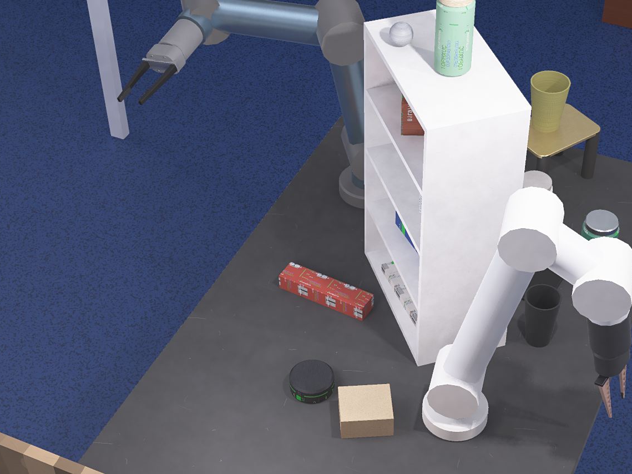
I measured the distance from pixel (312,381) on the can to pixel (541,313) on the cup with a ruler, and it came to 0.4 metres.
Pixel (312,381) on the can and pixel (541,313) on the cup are 0.4 metres apart.
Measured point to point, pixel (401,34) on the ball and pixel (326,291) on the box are 0.5 metres apart.
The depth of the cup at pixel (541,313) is 2 metres.
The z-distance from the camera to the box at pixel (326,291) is 2.2 metres.
